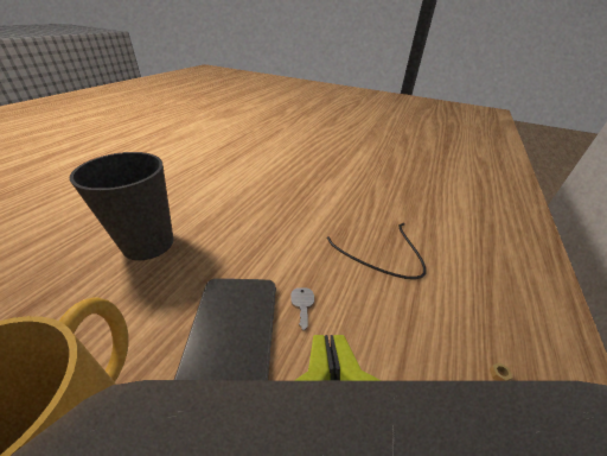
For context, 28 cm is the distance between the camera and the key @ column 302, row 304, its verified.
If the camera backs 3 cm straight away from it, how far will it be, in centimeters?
31 cm
